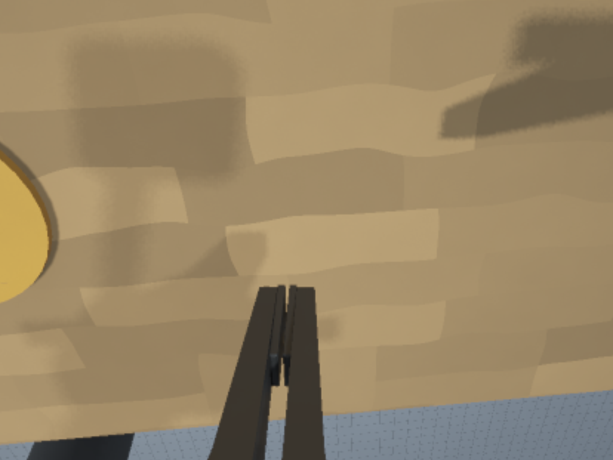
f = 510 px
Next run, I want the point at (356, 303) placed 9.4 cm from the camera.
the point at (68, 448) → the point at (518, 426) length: 153.1 cm
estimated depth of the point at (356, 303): 23.9 cm
